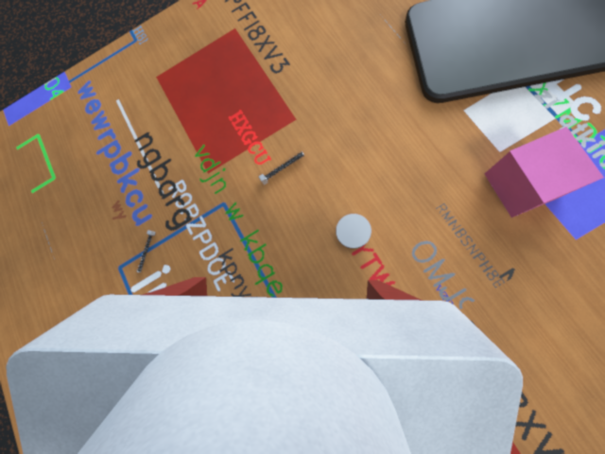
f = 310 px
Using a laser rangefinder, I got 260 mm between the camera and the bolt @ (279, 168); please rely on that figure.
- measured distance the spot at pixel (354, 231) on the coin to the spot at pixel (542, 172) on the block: 128 mm.
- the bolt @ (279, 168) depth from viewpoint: 260 mm.
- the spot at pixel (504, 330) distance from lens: 216 mm.
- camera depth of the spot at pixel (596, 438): 196 mm.
